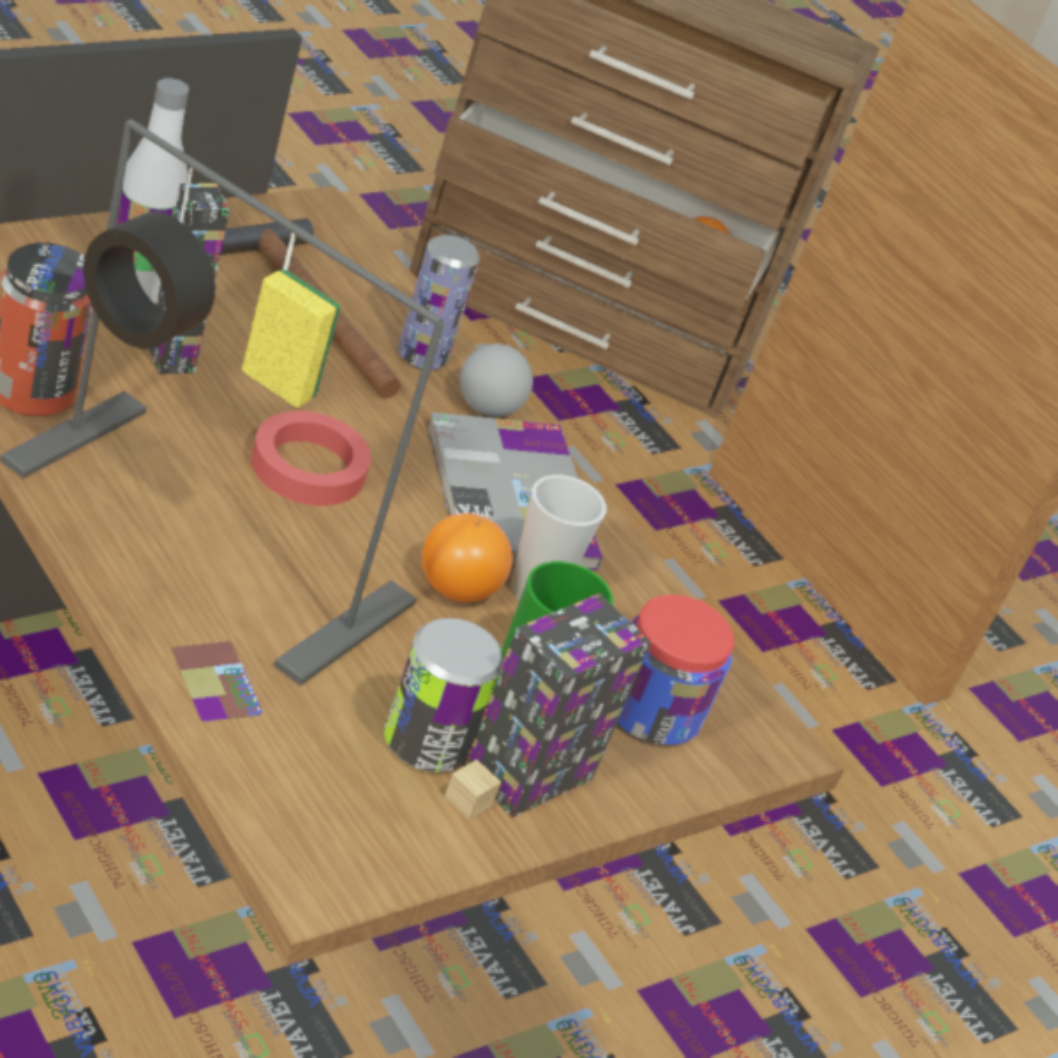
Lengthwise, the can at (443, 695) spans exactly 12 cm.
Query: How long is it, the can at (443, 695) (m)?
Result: 0.12 meters
